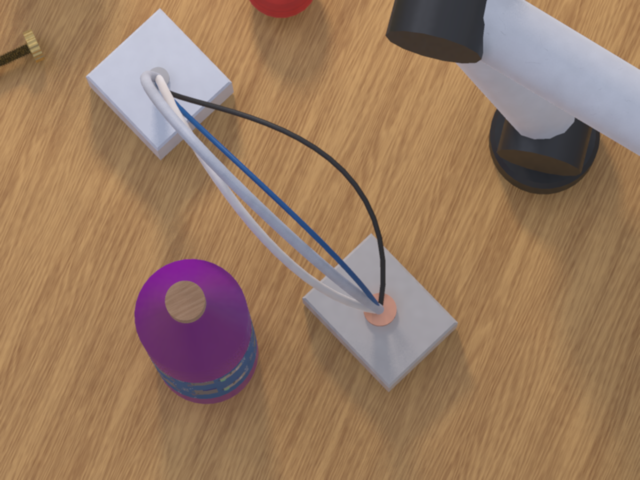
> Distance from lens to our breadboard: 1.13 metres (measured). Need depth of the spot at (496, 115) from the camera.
2.5 metres.
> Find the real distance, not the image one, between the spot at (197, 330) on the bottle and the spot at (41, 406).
0.32 metres.
